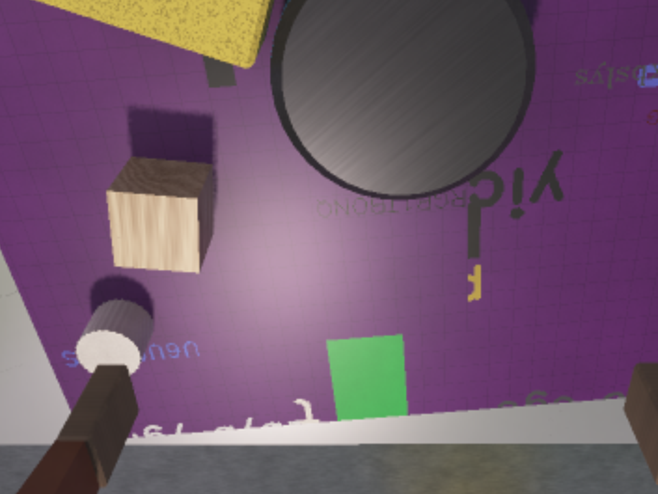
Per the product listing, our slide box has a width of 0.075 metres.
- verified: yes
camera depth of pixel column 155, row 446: 1.541 metres
